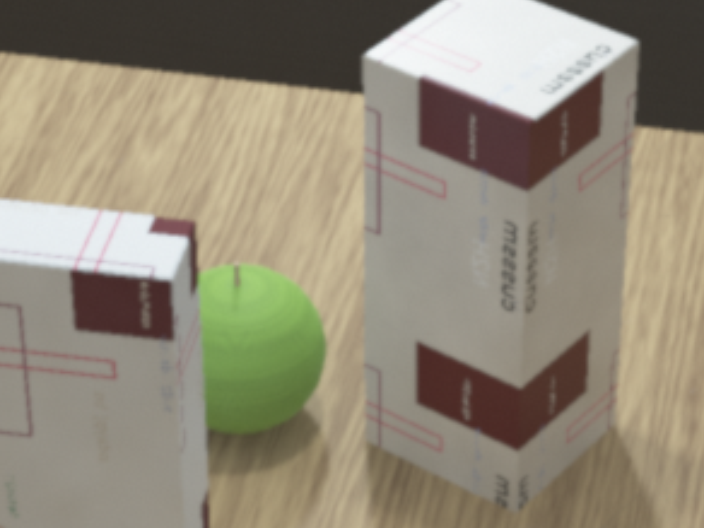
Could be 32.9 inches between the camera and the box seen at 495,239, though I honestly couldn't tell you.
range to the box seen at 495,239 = 42.1 inches
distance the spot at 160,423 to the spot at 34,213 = 3.3 inches
